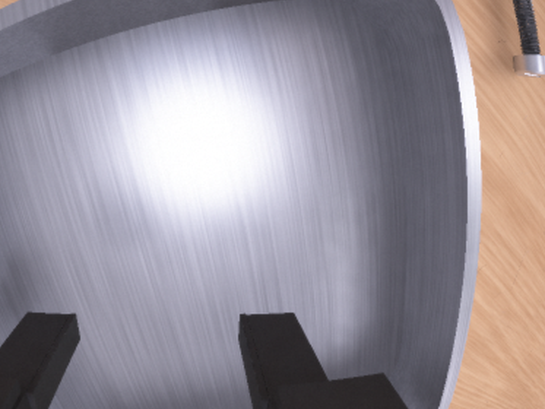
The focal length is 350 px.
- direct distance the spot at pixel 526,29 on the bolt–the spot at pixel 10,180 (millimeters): 256
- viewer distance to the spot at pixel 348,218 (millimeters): 150
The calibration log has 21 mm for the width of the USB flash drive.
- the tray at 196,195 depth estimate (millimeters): 135
